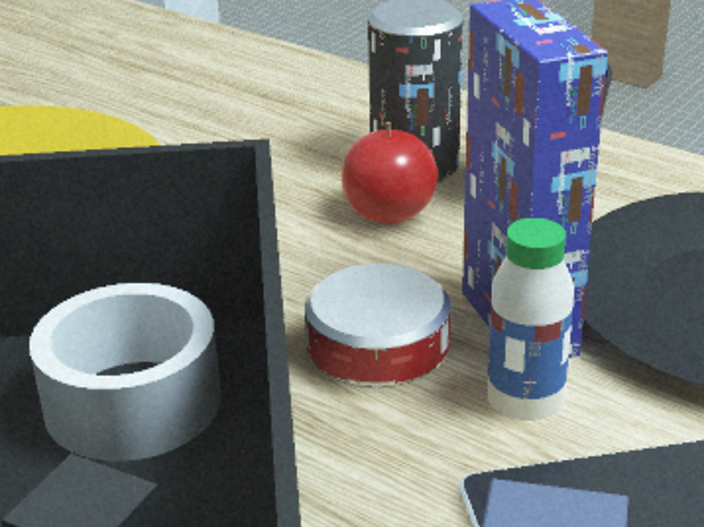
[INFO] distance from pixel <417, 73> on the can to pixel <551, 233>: 9.9 inches.
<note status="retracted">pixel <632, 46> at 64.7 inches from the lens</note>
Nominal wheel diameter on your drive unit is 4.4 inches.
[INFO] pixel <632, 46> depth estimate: 105.4 inches.
